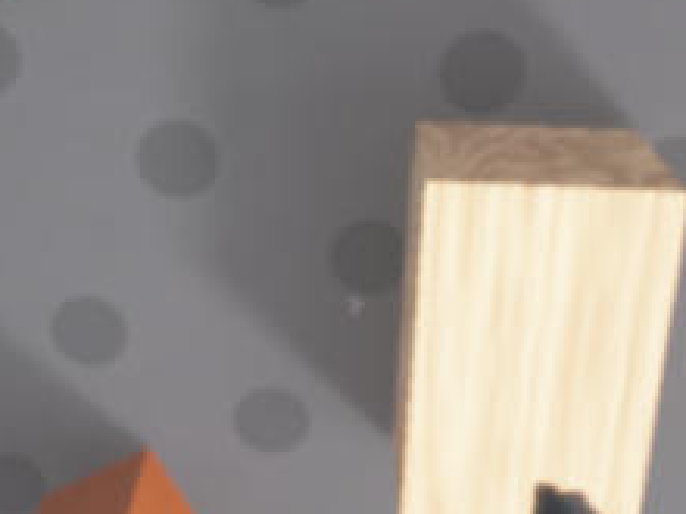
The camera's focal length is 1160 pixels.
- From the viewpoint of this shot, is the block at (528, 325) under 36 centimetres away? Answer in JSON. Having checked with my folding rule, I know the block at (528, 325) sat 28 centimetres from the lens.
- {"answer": true}
